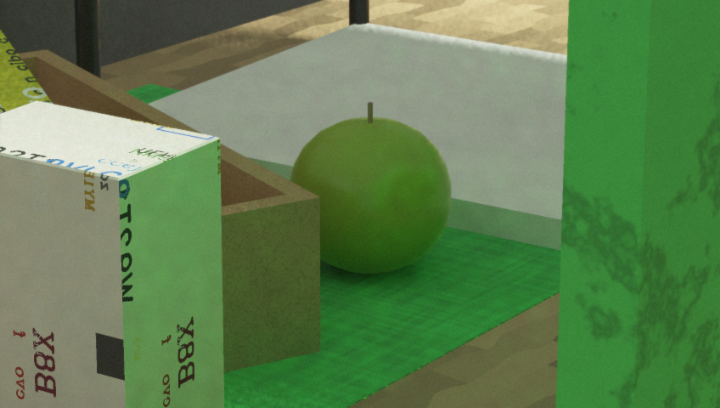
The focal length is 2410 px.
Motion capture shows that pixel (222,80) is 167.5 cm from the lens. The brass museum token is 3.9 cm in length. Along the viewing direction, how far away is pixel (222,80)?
167.5 cm

